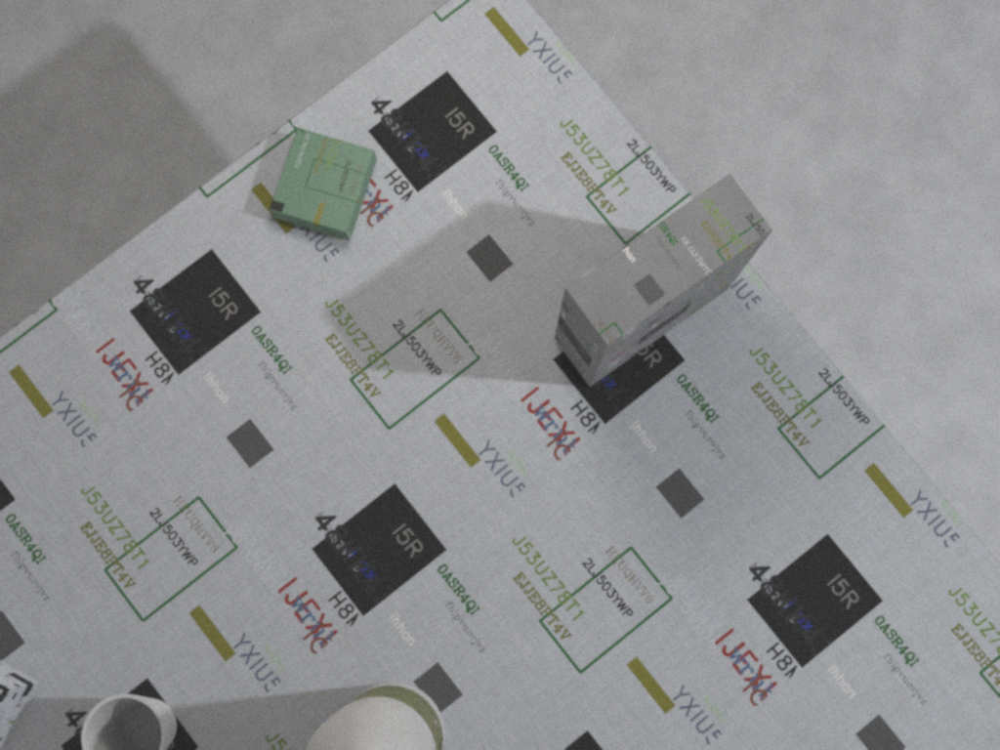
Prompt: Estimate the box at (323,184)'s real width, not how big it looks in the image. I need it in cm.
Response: In reality, the box at (323,184) is 7.5 centimetres wide.

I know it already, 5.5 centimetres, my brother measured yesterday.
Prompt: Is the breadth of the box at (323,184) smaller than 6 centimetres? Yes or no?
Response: yes

